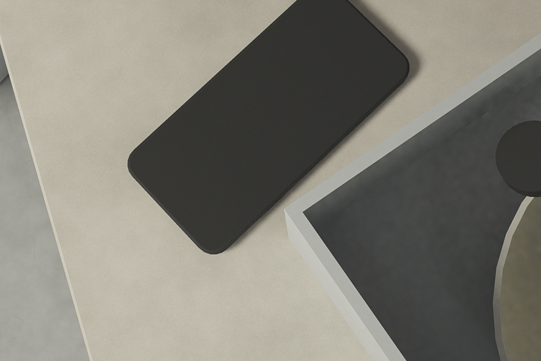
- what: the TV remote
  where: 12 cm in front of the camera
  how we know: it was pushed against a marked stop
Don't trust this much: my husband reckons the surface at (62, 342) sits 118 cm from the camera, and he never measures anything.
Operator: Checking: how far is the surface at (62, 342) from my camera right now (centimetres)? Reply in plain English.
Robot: Seen from the camera, the surface at (62, 342) lies at a depth of 134 cm.
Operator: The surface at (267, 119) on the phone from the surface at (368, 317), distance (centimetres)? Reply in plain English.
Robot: From the surface at (267, 119) on the phone to the surface at (368, 317) it is 16 cm.
